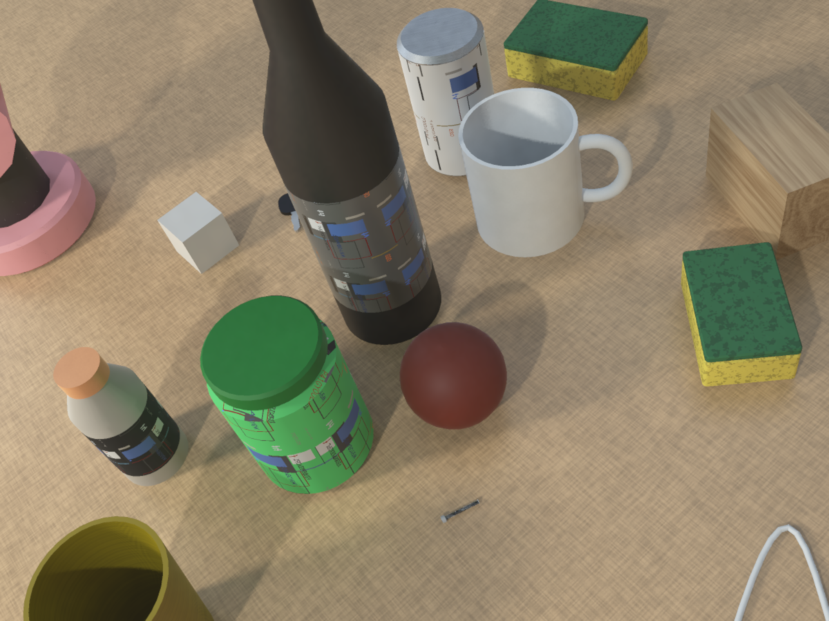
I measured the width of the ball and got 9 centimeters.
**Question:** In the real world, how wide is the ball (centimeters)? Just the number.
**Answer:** 9

